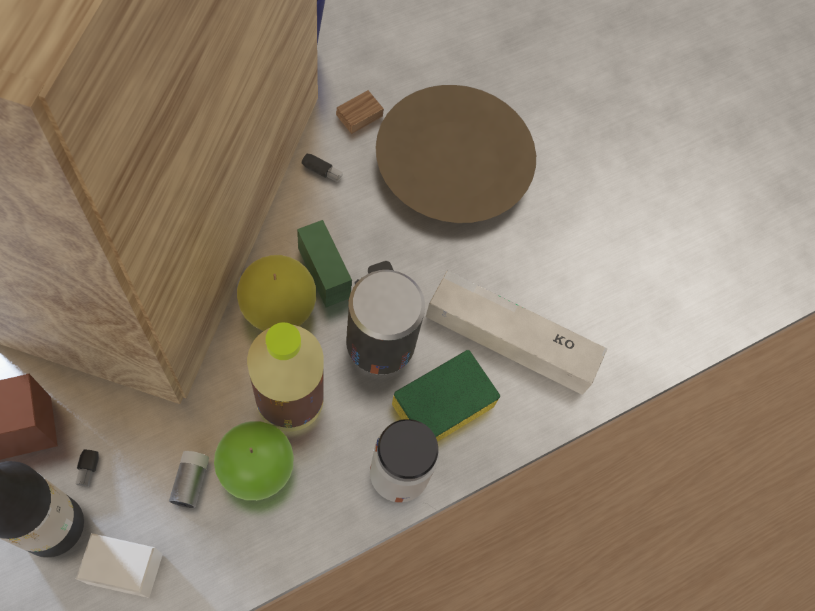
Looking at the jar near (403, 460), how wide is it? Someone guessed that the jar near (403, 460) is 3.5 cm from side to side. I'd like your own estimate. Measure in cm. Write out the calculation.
Depth ≈ 81.1 cm
Edge pixels: (375, 446), (432, 475)
Apparent span = √((432 - 375)² + (475 - 446)²) = 64 px
Focal length ≈ 900 px
True span = depth · apparent span / focal length = 81.1 · 64 / 900 = 5.8 cm
